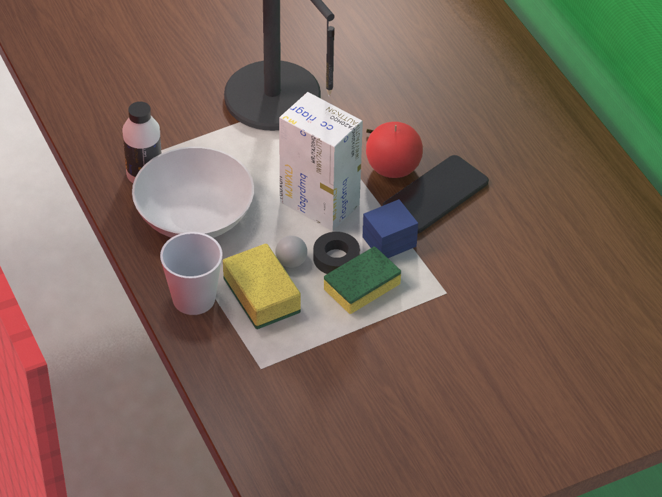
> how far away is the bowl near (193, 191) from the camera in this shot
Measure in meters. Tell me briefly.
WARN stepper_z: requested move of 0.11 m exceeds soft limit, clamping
About 2.66 m.
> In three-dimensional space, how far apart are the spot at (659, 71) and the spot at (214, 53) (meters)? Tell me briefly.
Roughly 0.66 m.
